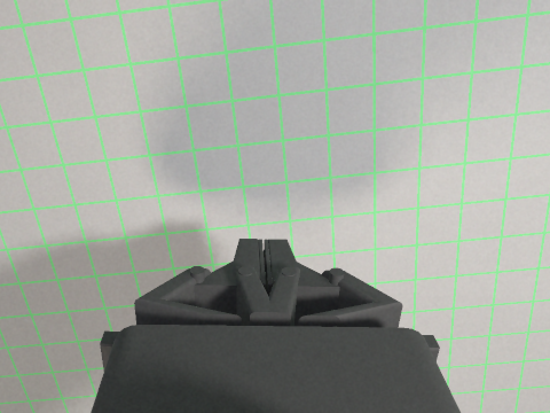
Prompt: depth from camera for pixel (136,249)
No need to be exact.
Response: Around 0.24 m.

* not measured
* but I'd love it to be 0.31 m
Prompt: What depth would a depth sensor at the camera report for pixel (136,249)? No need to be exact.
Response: Around 0.24 m.

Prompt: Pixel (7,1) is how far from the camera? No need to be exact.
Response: Around 0.19 m.

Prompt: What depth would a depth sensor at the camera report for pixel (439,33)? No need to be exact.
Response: Around 0.2 m.

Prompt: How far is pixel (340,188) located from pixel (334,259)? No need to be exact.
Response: Around 0.04 m.

